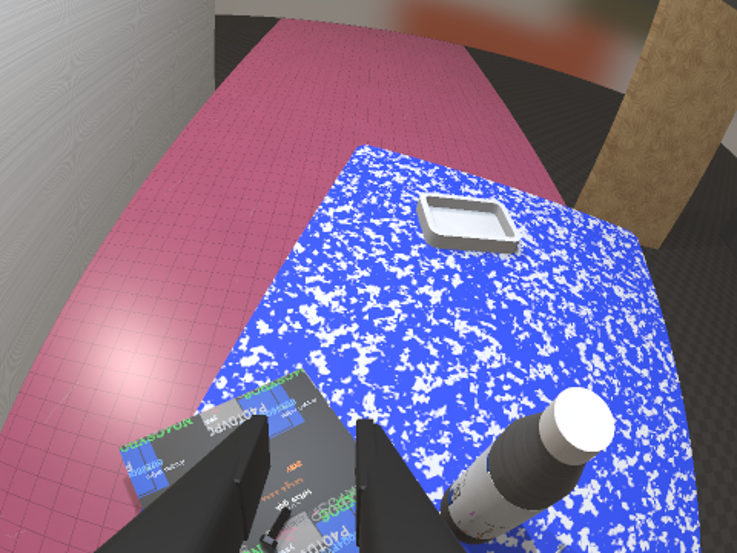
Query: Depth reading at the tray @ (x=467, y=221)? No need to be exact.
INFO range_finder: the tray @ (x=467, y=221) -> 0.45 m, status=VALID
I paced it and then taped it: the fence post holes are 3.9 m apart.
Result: You said it's 0.45 m.
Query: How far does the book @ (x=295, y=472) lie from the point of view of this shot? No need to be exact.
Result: Depth: 0.22 m.
